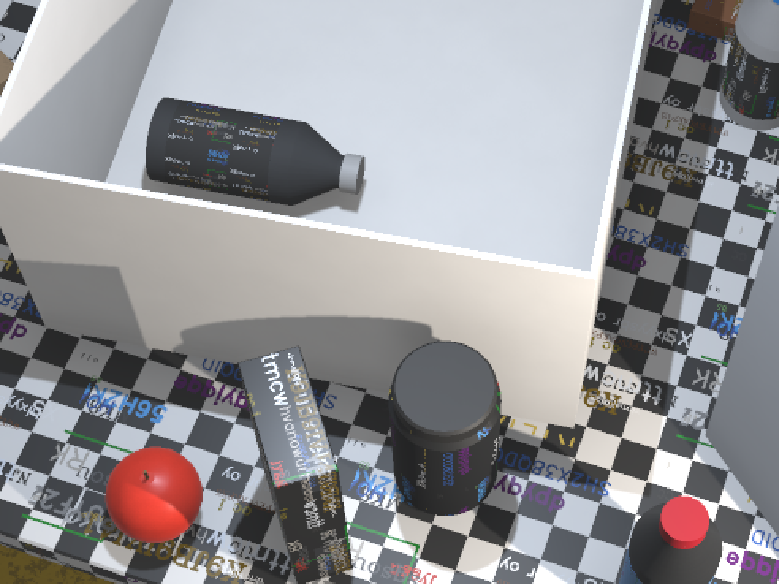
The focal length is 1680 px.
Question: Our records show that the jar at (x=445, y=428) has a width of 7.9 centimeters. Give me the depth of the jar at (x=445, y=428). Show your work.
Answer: True size = 7.9 cm (from the question)
Endpoints: (391, 428), (499, 428)
Size in the image = 499 - 391 = 108 px
Depth = focal length · true size / size in the image = 1680 · 7.9 / 108 = 122.9 cm
